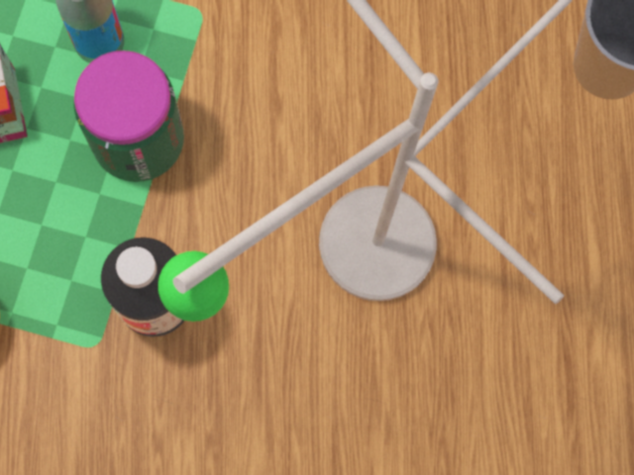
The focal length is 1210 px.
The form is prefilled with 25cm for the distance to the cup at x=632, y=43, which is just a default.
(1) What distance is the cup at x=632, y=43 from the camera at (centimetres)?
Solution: Approx. 94cm.
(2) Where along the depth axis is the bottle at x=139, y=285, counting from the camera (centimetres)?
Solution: Approx. 94cm.
